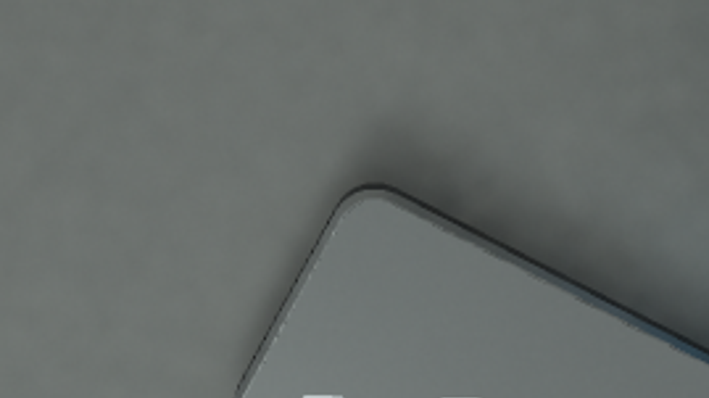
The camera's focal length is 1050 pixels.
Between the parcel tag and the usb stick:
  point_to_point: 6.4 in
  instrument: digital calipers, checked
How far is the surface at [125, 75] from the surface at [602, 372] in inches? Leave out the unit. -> 4.9
